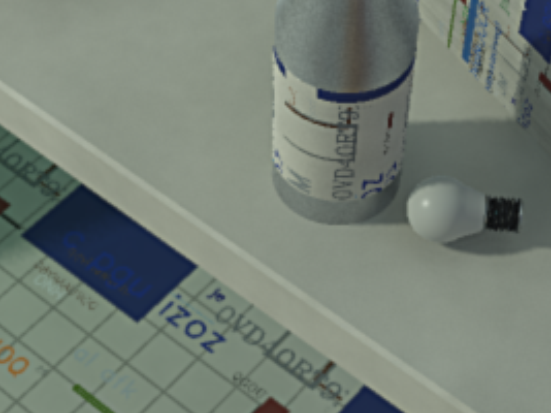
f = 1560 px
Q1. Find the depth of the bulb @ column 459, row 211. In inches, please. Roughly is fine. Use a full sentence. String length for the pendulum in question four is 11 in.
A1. The distance between the lens and the bulb @ column 459, row 211 is 23 in.

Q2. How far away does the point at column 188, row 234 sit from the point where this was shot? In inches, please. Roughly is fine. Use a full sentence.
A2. The range from the camera to the point at column 188, row 234 is 24 in.

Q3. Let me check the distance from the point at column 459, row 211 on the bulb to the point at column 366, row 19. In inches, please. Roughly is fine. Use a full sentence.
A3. The segment joining the point at column 459, row 211 on the bulb and the point at column 366, row 19 has a length of 4 in.

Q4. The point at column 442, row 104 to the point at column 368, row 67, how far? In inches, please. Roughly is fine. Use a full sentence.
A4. The segment joining the point at column 442, row 104 and the point at column 368, row 67 has a length of 4 in.

